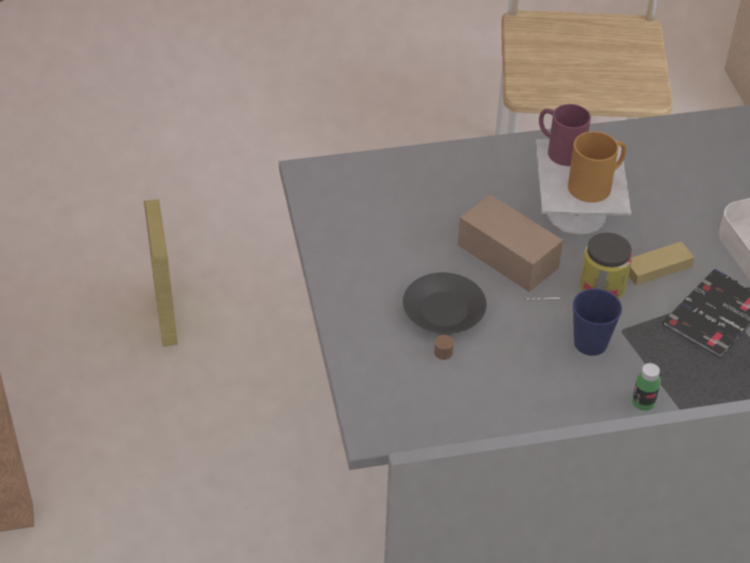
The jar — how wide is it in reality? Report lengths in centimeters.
9 centimeters
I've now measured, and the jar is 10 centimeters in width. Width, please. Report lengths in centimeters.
10 centimeters
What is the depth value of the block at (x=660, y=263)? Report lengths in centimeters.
339 centimeters
